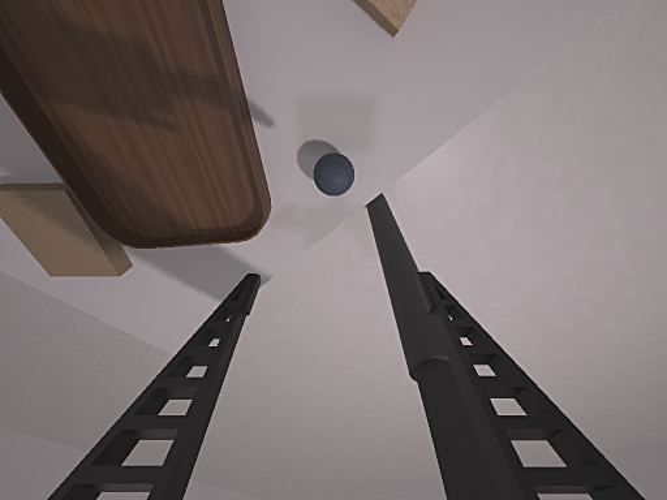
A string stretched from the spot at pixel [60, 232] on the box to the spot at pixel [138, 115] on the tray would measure 168mm.
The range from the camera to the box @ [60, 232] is 263mm.
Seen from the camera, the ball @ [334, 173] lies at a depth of 208mm.
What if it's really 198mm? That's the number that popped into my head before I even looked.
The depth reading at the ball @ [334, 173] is 208mm.
